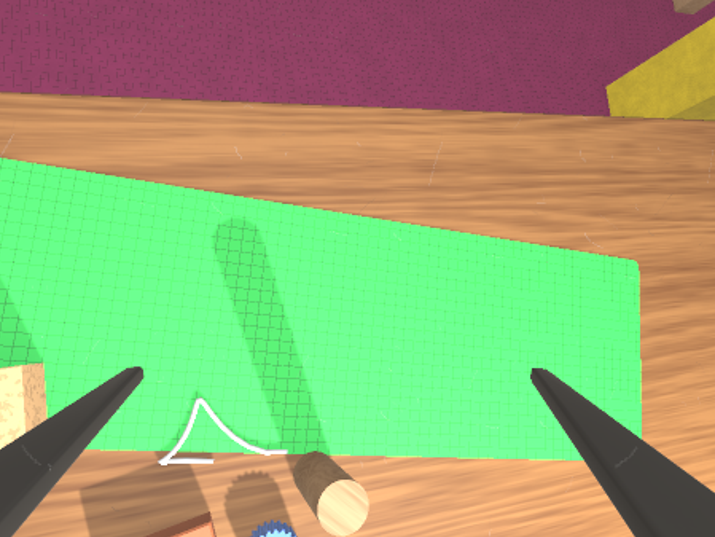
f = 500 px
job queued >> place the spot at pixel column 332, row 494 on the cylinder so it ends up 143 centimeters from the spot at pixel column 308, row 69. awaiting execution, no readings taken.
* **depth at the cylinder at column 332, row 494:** 30.8 centimeters
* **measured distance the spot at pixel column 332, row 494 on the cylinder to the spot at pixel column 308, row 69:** 138.8 centimeters
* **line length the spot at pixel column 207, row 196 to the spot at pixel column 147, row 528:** 25 centimeters
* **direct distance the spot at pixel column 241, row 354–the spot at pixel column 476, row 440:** 22 centimeters
